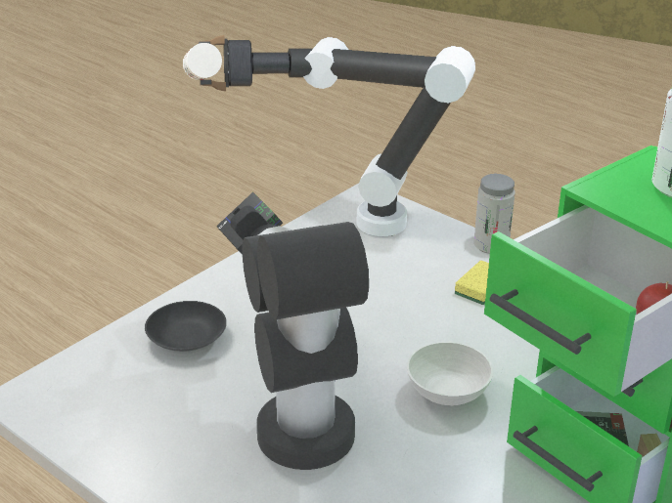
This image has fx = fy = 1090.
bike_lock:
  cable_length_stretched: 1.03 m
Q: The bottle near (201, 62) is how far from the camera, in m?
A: 1.9
